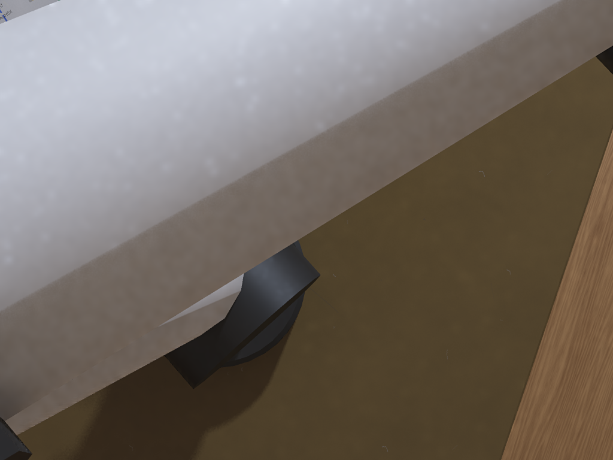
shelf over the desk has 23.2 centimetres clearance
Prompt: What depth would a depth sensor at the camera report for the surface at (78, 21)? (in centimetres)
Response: ~21.9 centimetres.

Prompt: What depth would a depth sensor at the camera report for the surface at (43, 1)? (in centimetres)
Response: ~72.4 centimetres.

